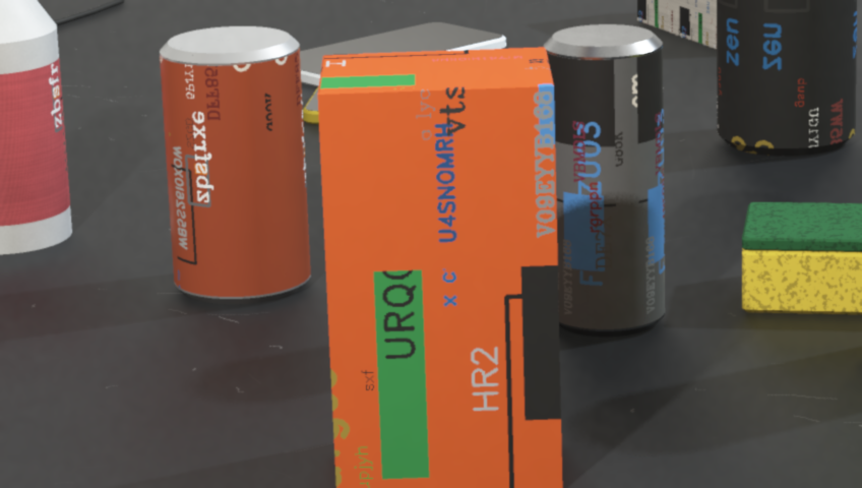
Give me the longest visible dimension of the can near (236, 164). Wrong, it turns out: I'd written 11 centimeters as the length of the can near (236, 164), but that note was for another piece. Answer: 13.3 centimeters
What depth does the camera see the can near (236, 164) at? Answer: 126.4 centimeters
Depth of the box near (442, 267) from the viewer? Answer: 102.3 centimeters
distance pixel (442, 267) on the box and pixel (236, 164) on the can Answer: 26.3 centimeters
